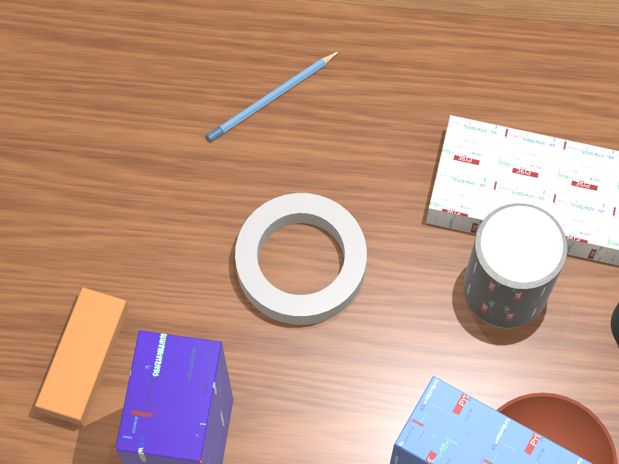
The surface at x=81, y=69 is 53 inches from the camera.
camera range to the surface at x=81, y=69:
53 inches
